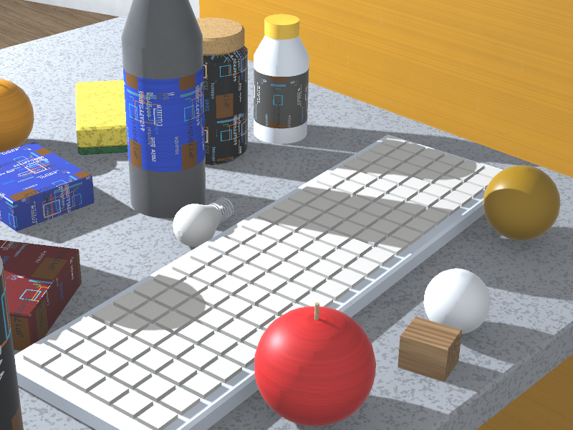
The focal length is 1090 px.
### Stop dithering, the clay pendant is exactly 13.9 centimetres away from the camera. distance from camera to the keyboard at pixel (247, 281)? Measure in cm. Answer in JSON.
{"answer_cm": 73.9}

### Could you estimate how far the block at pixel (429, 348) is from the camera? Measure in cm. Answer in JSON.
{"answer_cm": 66.4}

